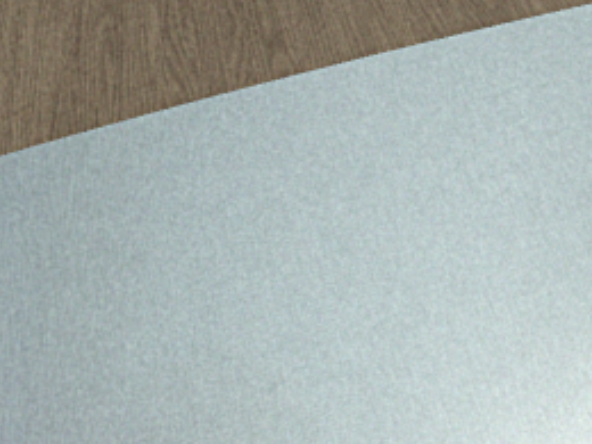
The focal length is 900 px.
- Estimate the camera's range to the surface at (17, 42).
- 86.6 in.
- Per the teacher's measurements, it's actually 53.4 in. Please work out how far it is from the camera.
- 53.4 in.
